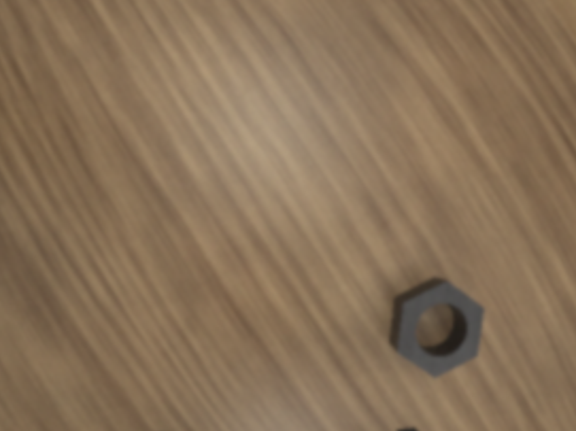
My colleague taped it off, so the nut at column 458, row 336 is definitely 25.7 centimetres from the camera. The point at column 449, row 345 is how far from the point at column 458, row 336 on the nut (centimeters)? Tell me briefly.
0.7 cm

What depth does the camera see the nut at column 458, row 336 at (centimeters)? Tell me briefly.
25.7 cm from the camera.

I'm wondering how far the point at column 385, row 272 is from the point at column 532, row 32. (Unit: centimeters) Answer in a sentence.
It comes to 18.3 cm.

